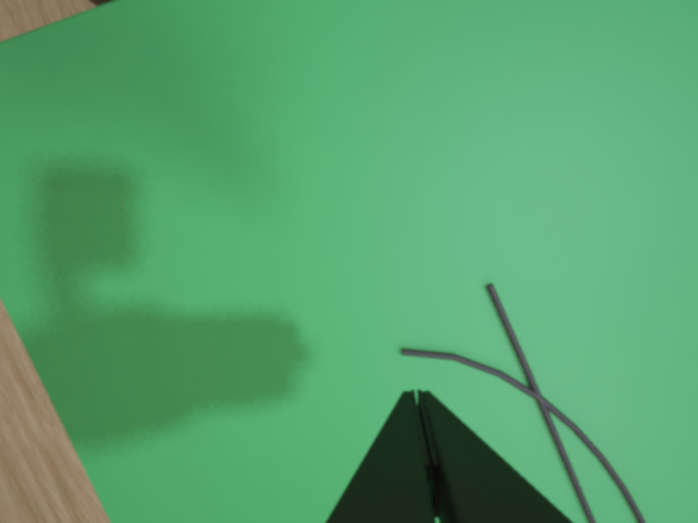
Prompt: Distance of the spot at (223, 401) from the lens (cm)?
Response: 21.1 centimeters

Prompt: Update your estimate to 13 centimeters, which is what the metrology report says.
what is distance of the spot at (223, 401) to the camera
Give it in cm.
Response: 13 centimeters

